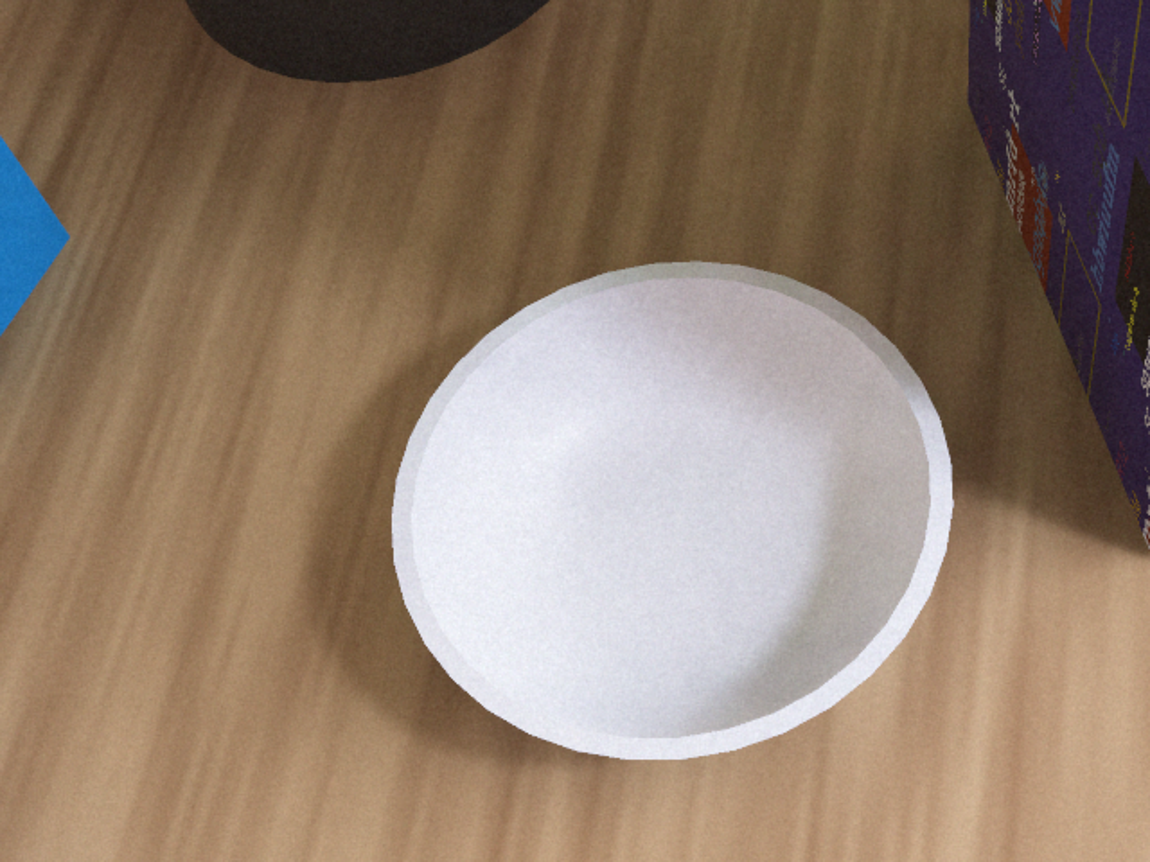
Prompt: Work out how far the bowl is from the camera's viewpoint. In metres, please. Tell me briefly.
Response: Somewhere near 0.273 m.

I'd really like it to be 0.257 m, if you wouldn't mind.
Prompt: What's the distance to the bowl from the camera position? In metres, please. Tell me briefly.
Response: Approximately 0.273 m.

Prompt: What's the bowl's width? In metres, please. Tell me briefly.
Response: Close to 0.079 m.

